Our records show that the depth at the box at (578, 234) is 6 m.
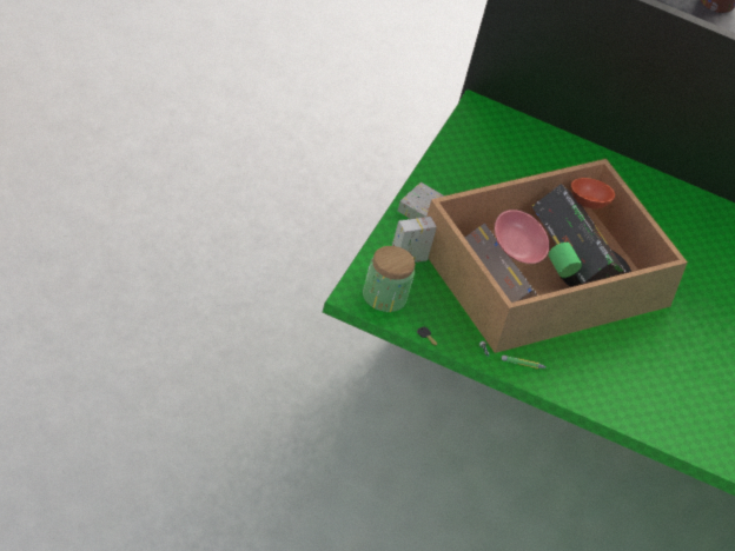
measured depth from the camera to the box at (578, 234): 6 m
